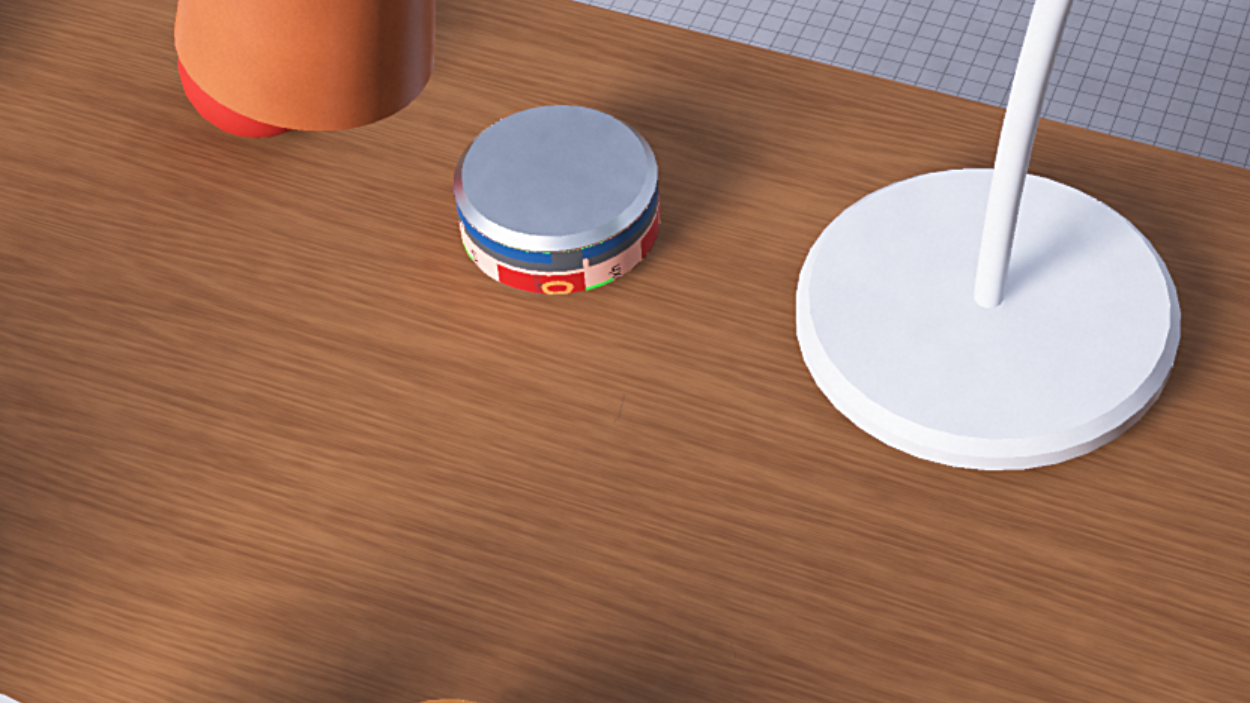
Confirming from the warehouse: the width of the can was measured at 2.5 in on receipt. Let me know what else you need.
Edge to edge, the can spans 2.5 in.
